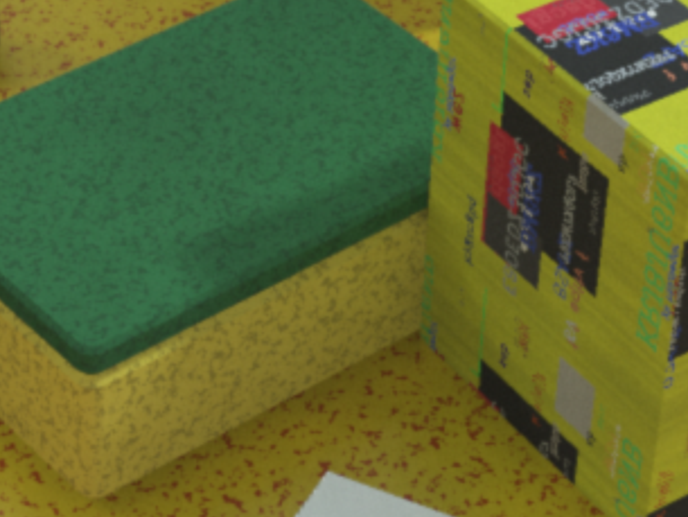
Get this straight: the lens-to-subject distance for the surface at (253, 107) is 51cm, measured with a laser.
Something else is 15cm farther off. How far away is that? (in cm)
66cm
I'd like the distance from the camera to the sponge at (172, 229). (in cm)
48.3cm
